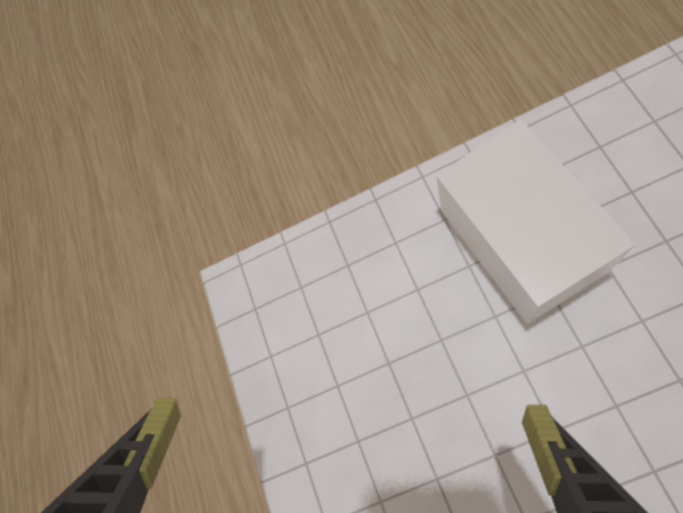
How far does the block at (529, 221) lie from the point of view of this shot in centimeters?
21.5
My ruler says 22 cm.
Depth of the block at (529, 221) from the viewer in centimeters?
22
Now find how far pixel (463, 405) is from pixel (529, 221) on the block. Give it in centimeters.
10.1
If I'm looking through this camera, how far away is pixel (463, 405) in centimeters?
24.3
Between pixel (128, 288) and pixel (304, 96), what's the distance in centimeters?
65.1
